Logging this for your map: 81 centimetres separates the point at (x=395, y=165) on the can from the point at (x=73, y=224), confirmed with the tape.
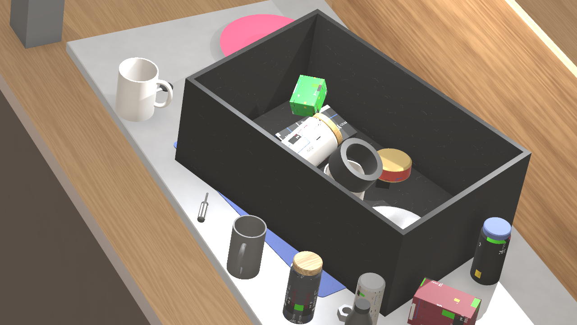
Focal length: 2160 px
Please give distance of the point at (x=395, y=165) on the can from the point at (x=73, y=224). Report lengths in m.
0.81 metres.
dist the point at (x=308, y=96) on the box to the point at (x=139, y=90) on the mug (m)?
0.36 metres.
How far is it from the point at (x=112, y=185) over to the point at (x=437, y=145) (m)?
1.35 metres.
